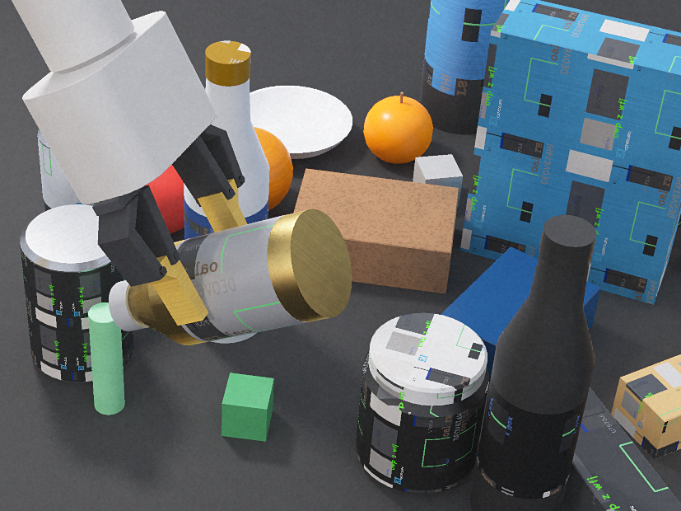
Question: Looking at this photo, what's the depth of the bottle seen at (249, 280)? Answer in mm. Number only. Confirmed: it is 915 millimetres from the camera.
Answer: 915

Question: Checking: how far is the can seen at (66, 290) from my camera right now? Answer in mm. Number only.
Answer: 1156

